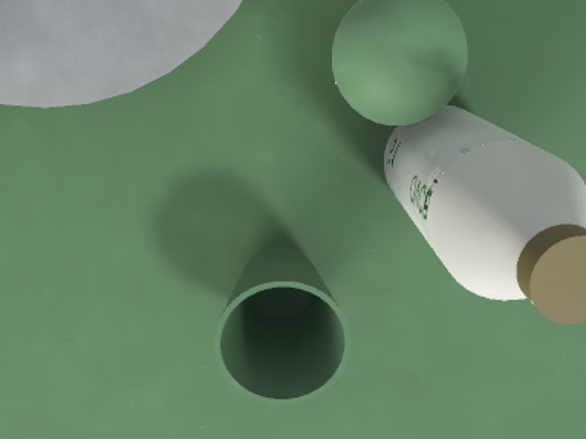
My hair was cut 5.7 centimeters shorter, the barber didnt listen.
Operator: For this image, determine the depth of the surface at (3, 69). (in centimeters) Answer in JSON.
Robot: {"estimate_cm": 37.5}
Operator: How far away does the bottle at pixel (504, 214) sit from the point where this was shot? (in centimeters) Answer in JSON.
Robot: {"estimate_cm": 25.2}
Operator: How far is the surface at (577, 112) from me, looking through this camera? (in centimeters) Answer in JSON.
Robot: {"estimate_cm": 40.5}
